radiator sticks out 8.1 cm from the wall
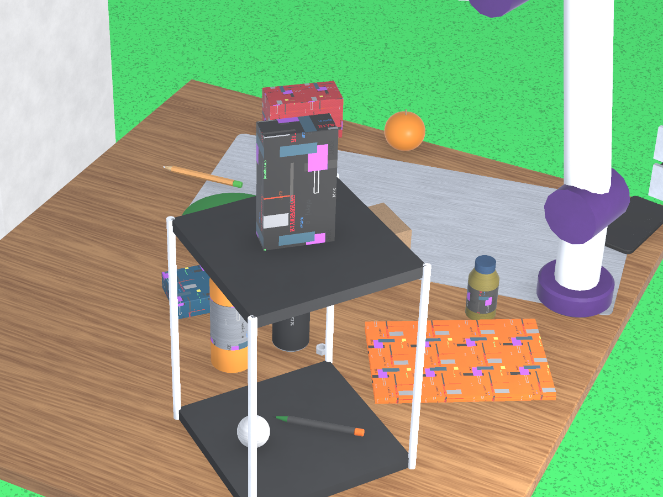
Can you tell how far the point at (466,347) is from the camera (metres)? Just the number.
2.27

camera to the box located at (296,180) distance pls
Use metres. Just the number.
1.86

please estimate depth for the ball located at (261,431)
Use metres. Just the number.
2.05

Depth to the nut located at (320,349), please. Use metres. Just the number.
2.26

